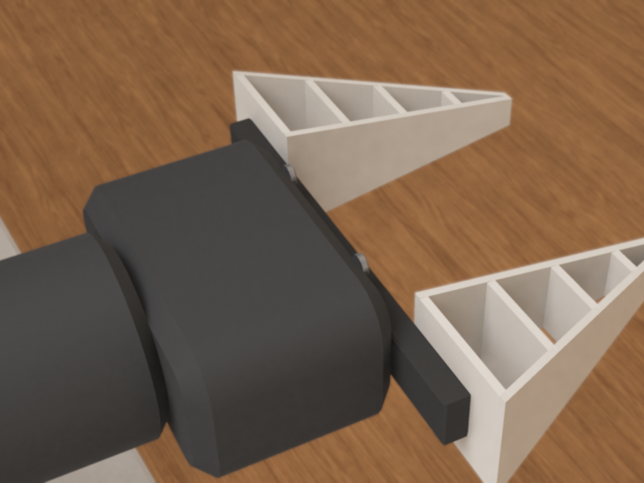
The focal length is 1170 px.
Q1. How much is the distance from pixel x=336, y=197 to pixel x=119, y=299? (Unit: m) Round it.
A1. 0.08 meters.

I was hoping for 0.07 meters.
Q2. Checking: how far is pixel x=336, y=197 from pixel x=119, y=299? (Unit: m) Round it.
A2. 0.08 meters.

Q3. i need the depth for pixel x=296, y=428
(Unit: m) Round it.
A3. 0.23 meters.

